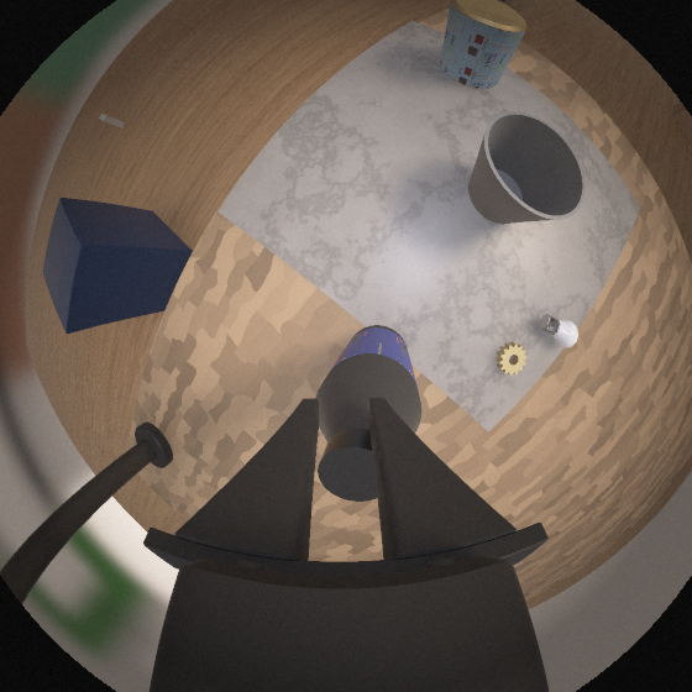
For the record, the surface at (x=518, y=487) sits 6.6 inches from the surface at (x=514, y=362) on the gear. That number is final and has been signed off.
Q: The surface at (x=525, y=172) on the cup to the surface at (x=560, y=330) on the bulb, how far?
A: around 5.2 inches
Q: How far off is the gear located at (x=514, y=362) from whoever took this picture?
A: around 7.5 inches
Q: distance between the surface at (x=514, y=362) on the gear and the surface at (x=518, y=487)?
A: 6.6 inches
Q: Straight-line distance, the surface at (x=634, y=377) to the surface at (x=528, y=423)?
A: around 6.9 inches
